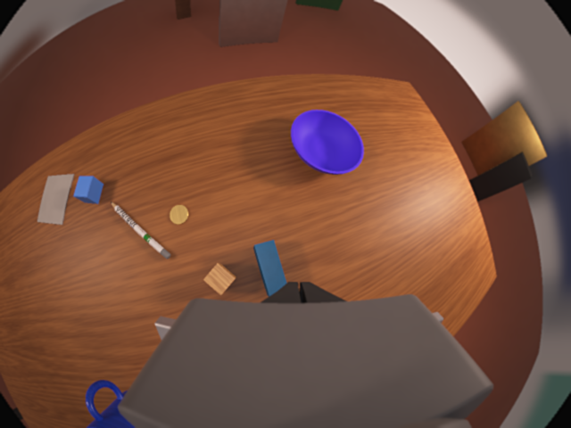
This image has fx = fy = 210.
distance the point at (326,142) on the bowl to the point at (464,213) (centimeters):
35.4
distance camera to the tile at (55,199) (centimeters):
18.9
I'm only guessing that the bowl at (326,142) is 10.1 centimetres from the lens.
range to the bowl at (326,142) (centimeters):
30.2
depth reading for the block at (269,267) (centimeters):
21.3
